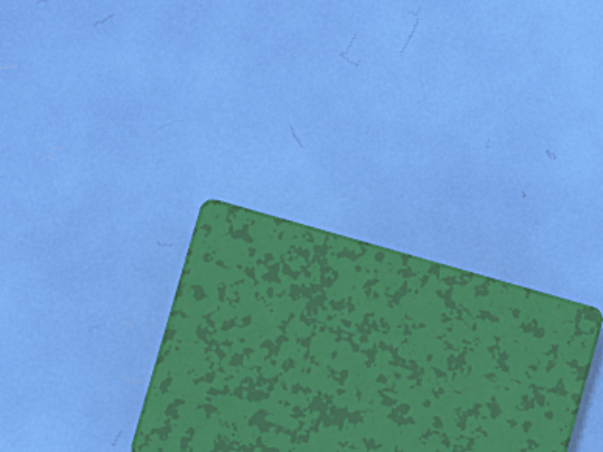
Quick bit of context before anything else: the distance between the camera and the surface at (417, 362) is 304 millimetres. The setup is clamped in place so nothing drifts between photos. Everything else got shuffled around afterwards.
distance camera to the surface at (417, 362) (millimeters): 304
